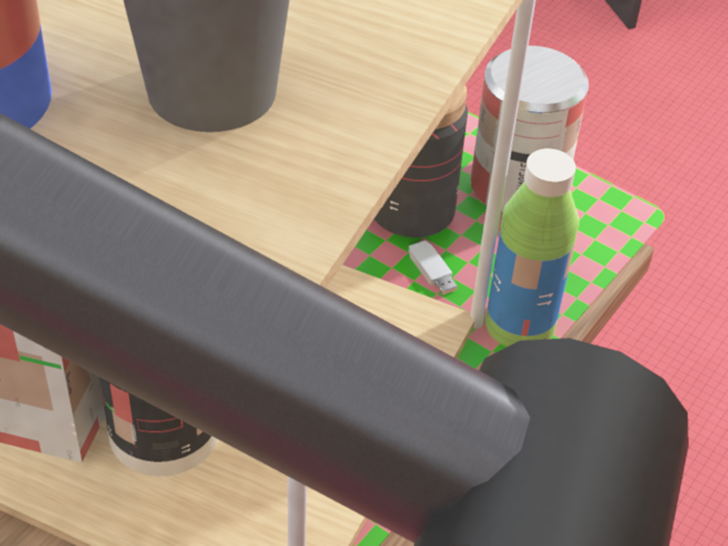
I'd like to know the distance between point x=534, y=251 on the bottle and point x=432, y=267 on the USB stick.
12.5 centimetres.

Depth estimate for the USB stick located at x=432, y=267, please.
94.1 centimetres.

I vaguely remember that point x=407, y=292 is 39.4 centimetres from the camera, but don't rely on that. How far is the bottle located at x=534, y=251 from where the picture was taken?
83.1 centimetres.

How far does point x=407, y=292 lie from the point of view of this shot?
92.1 centimetres.

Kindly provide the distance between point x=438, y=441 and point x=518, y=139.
60.9 centimetres.

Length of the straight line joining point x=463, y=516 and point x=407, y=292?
58.4 centimetres.

